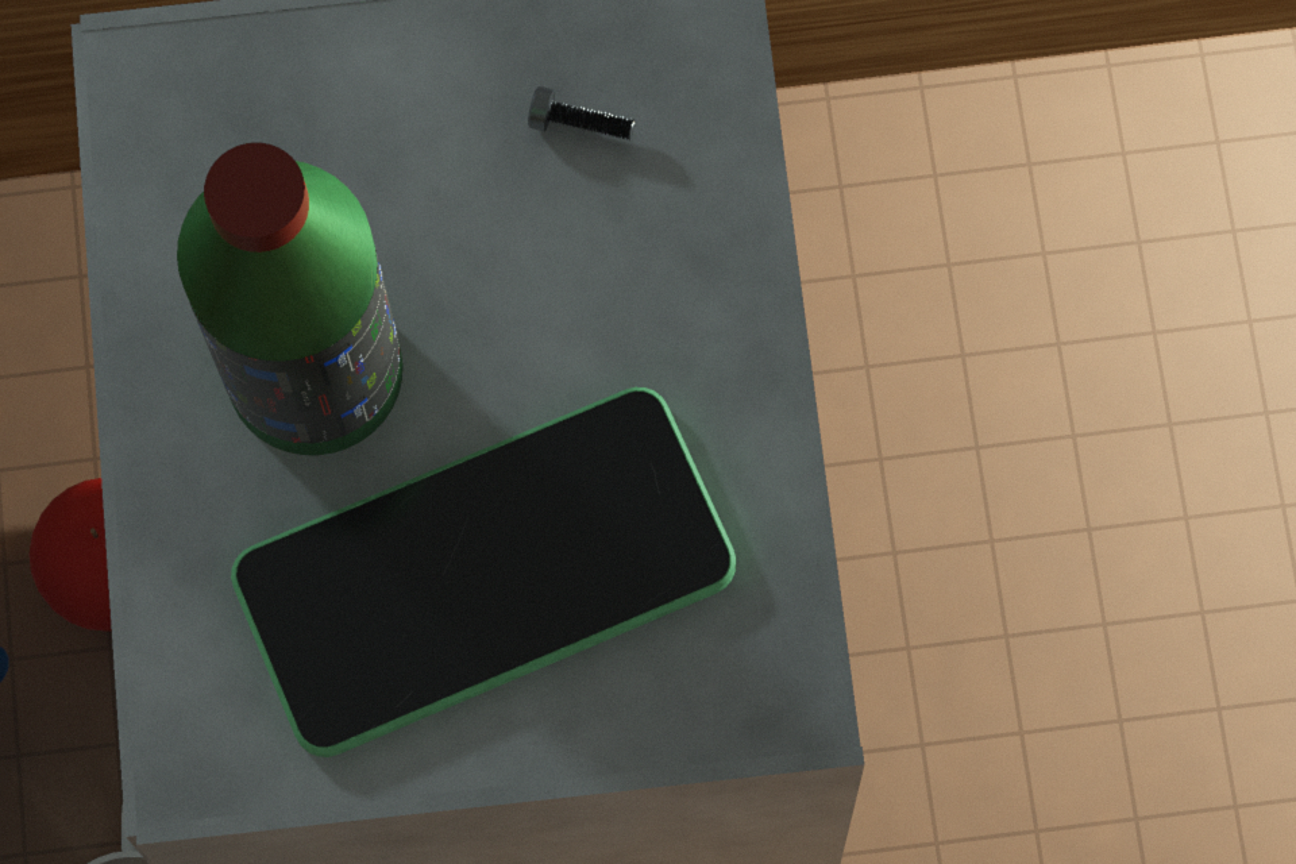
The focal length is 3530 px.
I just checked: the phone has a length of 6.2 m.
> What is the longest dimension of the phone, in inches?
It looks closer to 6.2 in, so I'd double-check that 6.2 m.
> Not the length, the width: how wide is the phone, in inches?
3 in.
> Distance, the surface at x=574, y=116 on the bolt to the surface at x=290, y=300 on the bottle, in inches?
7.4 in.
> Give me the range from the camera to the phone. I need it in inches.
46.6 in.
